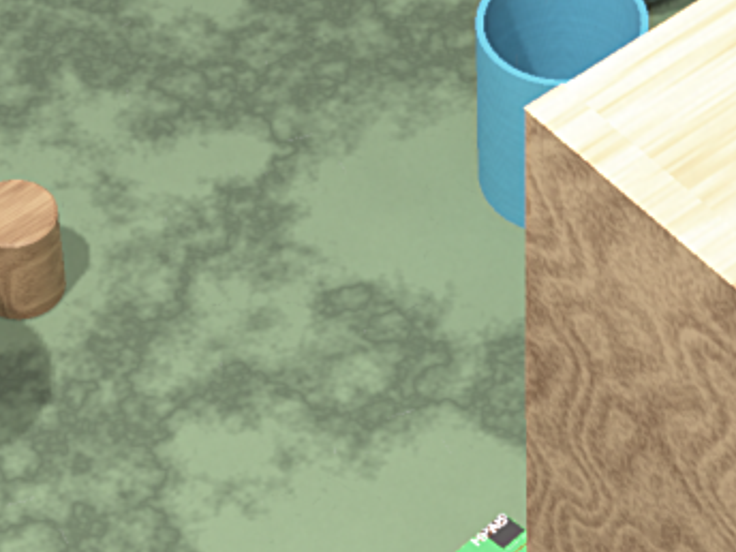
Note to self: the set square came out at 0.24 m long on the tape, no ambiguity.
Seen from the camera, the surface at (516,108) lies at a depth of 2.07 m.
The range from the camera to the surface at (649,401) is 1.57 m.
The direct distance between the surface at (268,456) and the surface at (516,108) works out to 0.18 m.
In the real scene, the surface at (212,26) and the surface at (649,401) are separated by 0.68 m, point to point.
